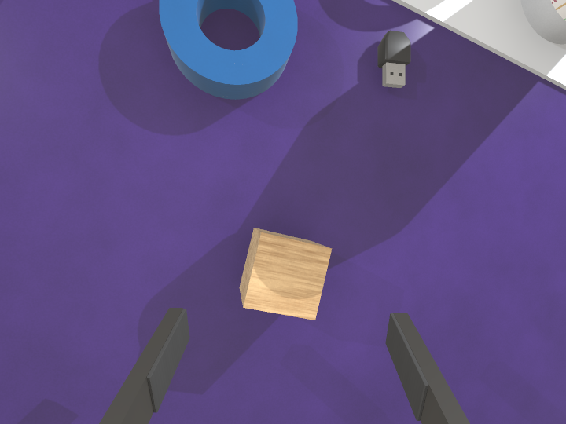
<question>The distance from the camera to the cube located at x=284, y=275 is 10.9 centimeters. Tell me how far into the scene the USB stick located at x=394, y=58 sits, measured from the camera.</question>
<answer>13.8 centimeters.</answer>
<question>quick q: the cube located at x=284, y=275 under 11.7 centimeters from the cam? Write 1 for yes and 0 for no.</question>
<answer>1</answer>
